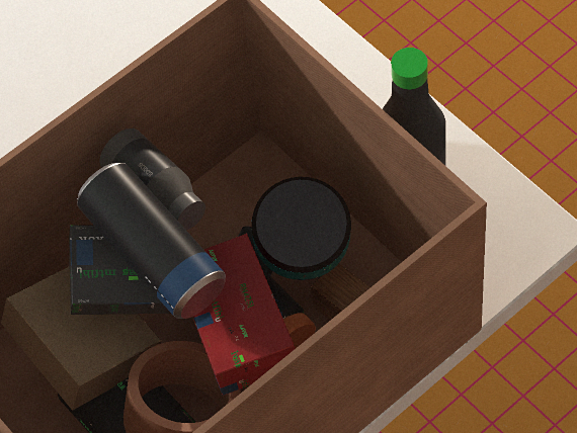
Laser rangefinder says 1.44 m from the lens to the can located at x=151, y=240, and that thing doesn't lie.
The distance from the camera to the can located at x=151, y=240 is 1.44 m.
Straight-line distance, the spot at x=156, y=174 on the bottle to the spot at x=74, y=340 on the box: 0.15 m.
